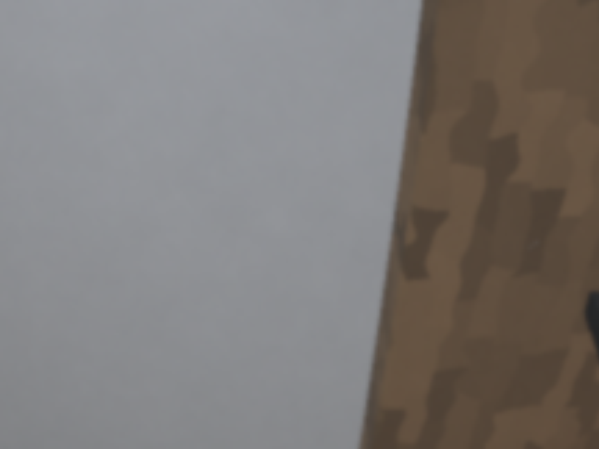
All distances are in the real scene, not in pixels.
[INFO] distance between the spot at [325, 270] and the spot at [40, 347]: 24.7 inches.
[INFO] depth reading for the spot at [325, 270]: 51.7 inches.
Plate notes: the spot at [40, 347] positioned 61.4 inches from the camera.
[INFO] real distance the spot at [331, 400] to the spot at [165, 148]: 28 inches.
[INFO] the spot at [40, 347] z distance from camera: 61.4 inches.
